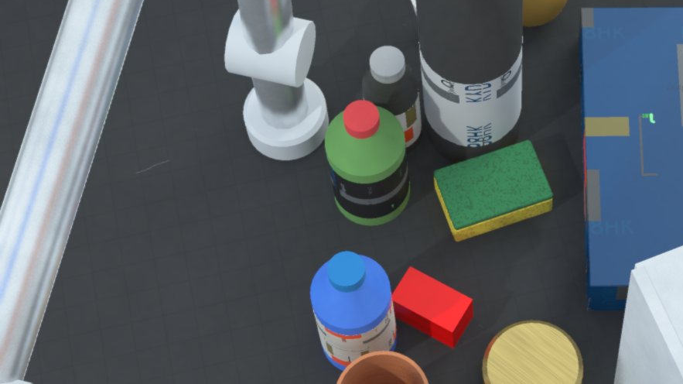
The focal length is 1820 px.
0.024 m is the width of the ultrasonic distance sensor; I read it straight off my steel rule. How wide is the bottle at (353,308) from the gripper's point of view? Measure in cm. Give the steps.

Depth ≈ 147.6 cm
Edge pixels: (315, 318), (391, 299)
Apparent span = √((391 - 315)² + (318 - 299)²) = 78 px
Physical span = depth × apparent span / focal length = 147.6 × 78 / 1820 = 6.3 cm
